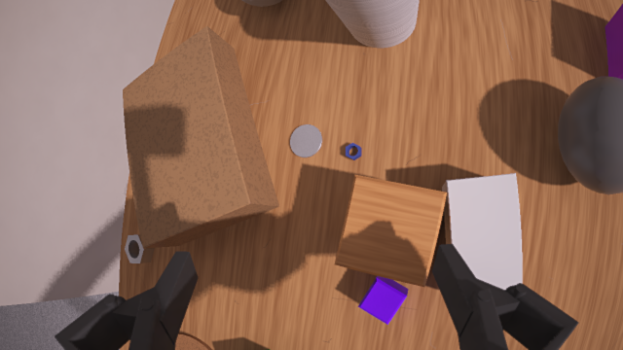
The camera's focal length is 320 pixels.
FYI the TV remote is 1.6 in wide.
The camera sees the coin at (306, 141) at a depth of 8.5 in.
